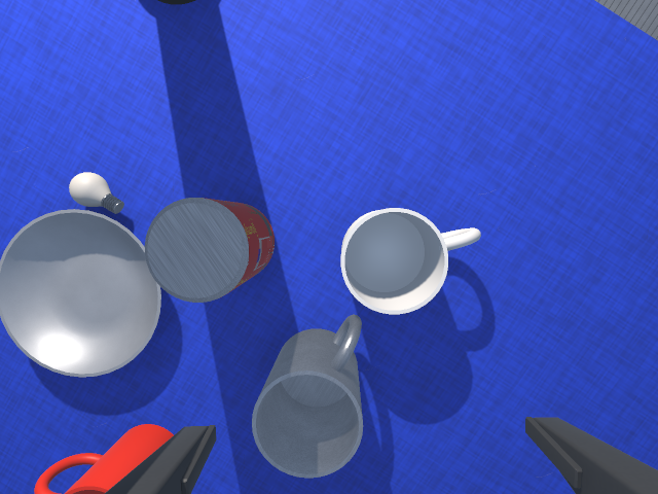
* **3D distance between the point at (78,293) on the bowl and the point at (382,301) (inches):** 12
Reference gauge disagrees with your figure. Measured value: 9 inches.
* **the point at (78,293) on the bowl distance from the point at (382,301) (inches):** 9
